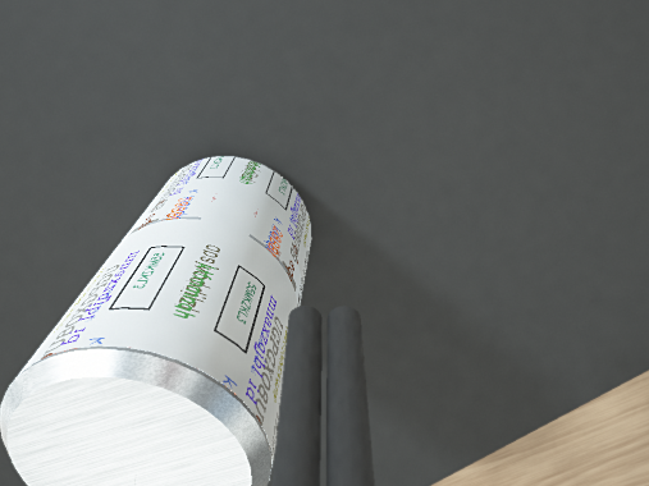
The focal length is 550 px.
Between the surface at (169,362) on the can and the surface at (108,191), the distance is 5in.
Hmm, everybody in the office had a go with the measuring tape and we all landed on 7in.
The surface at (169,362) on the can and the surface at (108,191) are 7in apart.
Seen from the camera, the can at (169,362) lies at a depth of 6in.
